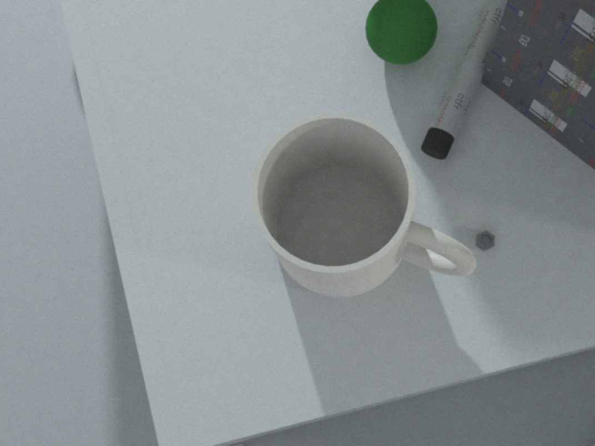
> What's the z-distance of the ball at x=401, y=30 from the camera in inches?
21.4
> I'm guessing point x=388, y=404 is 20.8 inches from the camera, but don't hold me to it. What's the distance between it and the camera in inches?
32.5
